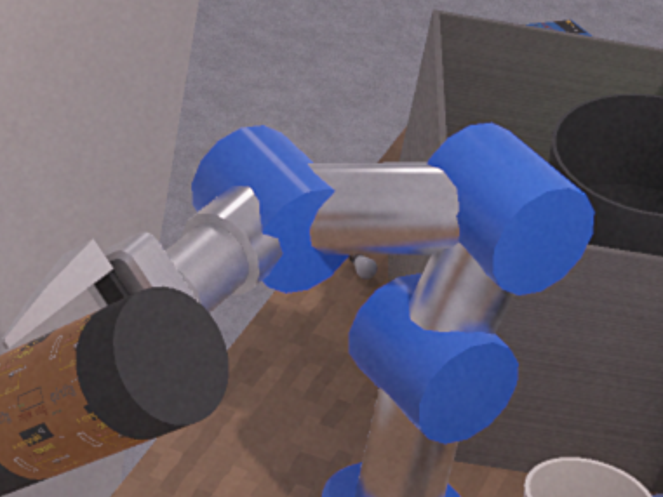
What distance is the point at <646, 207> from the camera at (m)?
Estimated at 1.98 metres.
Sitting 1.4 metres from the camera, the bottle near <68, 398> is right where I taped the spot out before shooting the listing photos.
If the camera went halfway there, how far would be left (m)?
It works out to 0.7 metres.
